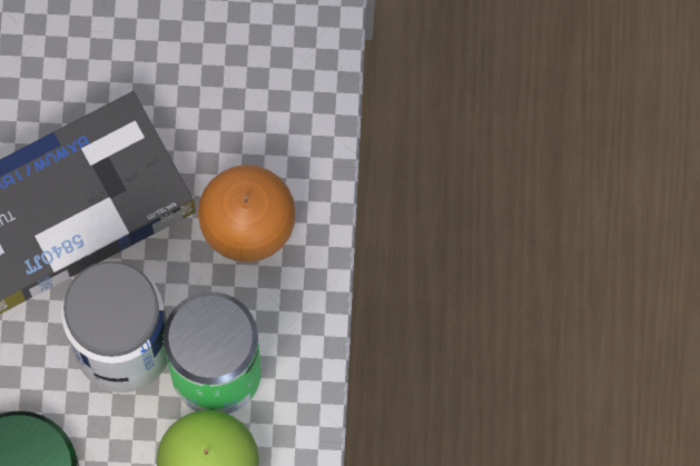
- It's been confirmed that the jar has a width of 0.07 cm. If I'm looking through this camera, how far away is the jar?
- 1.89 m
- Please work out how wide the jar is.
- 0.07 cm can't be right. It looks like about 0.07 m.
